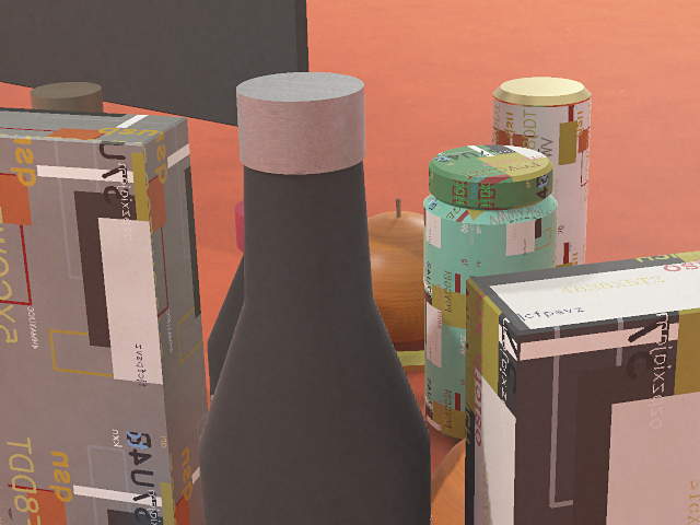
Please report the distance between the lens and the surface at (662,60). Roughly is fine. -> 139 centimetres
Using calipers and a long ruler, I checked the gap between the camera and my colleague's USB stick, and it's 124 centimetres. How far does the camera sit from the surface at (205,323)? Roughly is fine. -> 77 centimetres
